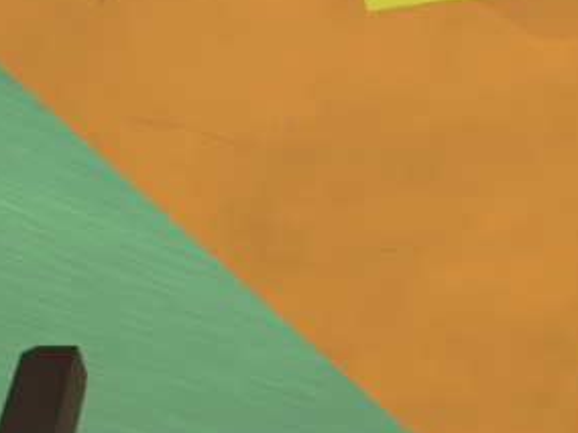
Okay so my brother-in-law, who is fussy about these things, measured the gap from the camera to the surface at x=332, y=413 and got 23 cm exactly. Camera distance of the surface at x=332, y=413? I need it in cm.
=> The stated value is 23 cm.
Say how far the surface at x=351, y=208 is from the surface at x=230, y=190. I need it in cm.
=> It comes to 2.3 cm.
